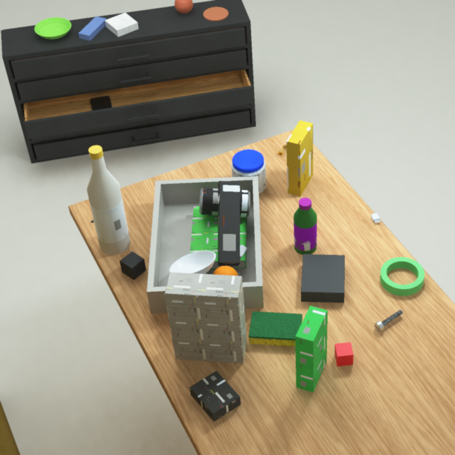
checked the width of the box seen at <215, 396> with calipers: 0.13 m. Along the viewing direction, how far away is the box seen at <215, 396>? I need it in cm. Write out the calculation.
Actual size ≈ 13.0 cm (your figure)
Endpoints: (201, 380), (229, 411)
Size in the image = √((229 - 201)² + (411 - 380)²) = 42 px
Focal length ≈ 920 px
Depth = focal length × actual size / size in the image = 920 × 13.0 / 42 = 284.8 cm
